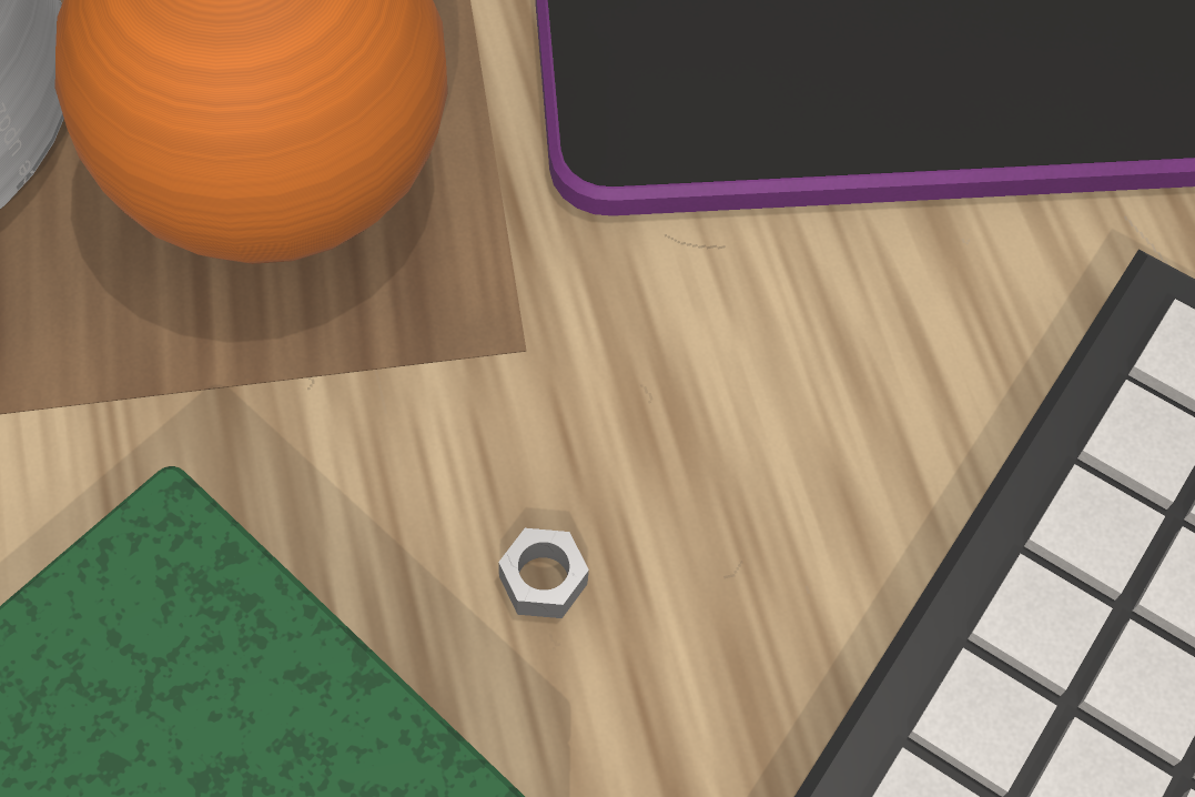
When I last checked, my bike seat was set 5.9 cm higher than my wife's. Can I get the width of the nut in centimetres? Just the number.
1.4
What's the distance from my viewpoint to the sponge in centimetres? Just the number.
22.9
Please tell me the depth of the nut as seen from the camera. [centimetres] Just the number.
27.2
